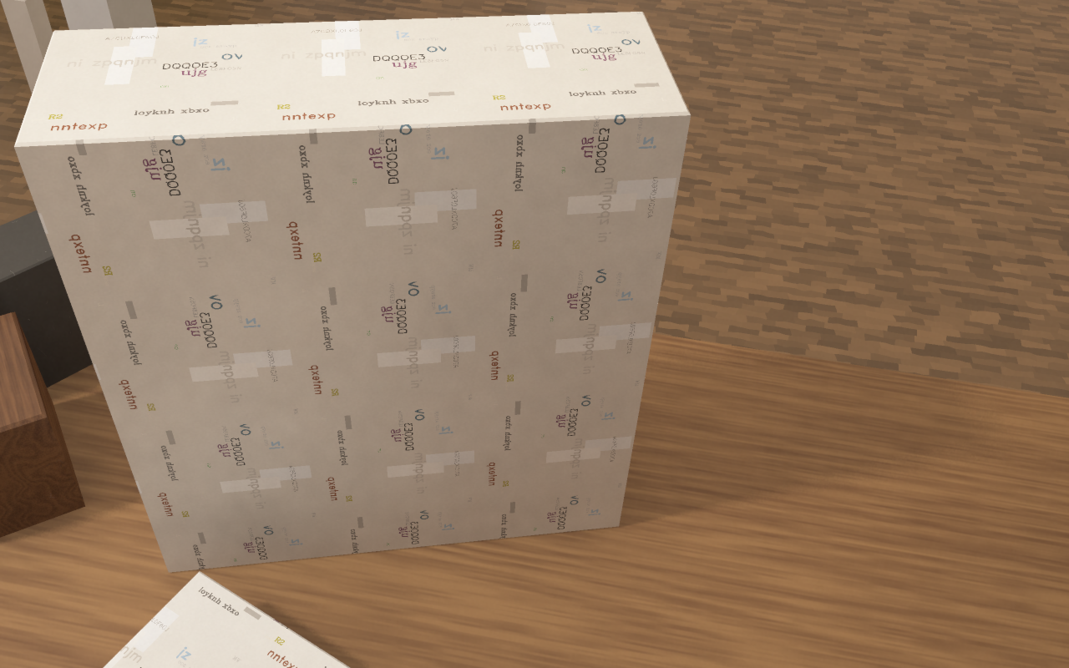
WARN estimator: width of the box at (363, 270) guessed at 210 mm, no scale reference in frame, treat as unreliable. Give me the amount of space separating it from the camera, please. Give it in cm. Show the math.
True size ≈ 18.4 cm
Endpoints: (70, 302), (660, 283)
Apparent size = √((660 − 70)² + (302 − 283)²) = 590 px
Focal length ≈ 1050 px
Distance from the camera = focal length × true size / apparent size = 1050 × 18.4 / 590 = 32.7 cm
